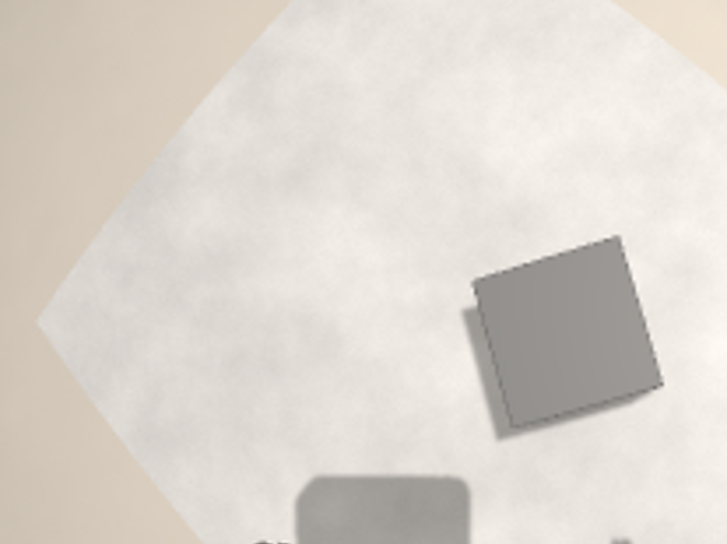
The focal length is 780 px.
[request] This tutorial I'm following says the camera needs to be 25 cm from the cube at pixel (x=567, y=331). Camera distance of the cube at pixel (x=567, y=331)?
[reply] 28 cm
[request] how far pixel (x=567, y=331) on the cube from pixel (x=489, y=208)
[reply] 10 cm
